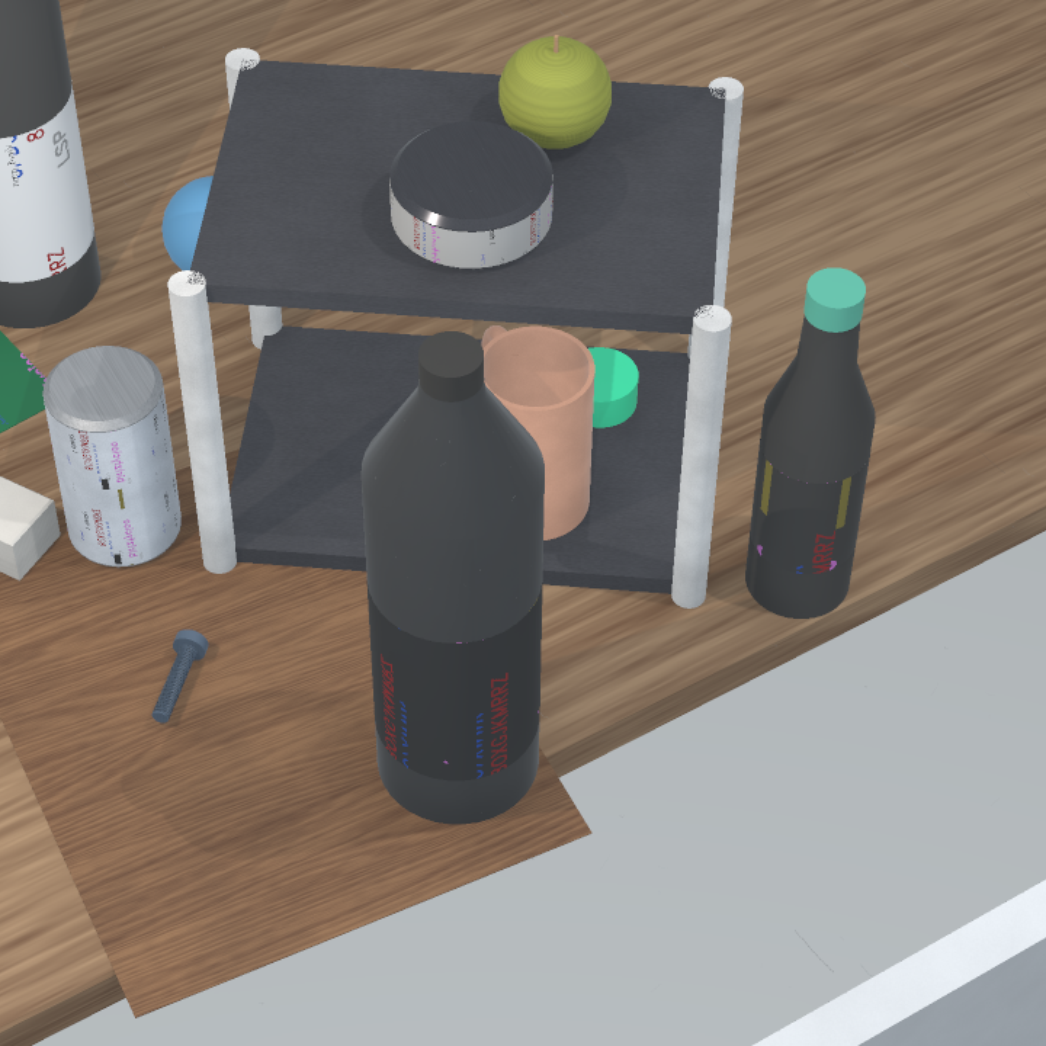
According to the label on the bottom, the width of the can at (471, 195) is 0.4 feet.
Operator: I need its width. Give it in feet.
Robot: 0.4 feet
